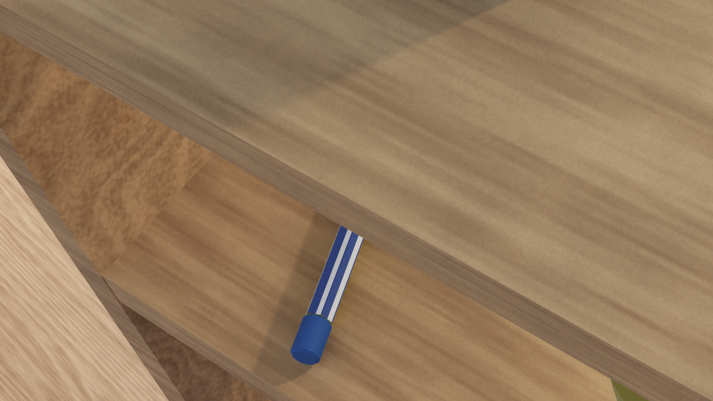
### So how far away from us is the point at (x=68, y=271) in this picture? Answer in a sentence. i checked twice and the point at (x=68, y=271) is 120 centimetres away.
In camera coordinates, the point at (x=68, y=271) has a depth of 120 centimetres.

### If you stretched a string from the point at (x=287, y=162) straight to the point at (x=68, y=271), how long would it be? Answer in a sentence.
The direct distance between the point at (x=287, y=162) and the point at (x=68, y=271) works out to 76.3 centimetres.

